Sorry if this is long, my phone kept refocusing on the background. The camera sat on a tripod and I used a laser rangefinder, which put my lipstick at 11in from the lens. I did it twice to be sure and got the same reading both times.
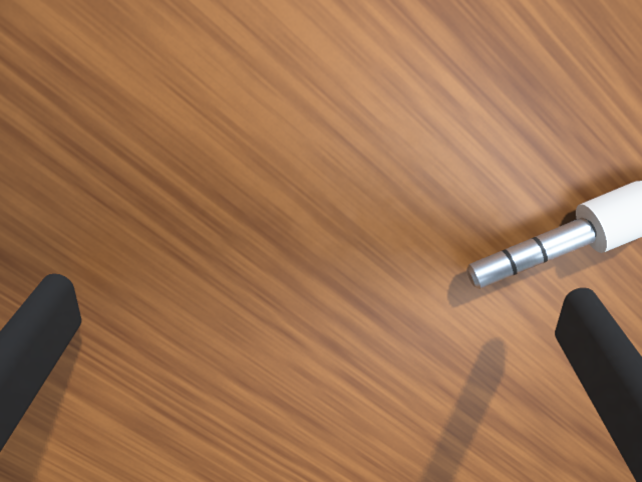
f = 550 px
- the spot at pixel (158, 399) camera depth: 6in
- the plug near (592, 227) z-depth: 5in
